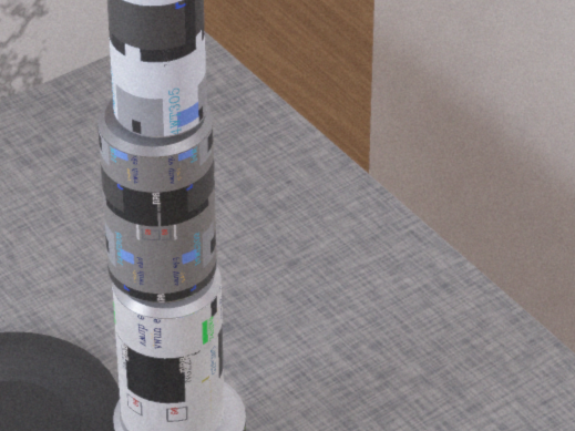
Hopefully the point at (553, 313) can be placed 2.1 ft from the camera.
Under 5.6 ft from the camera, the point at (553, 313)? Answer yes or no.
no
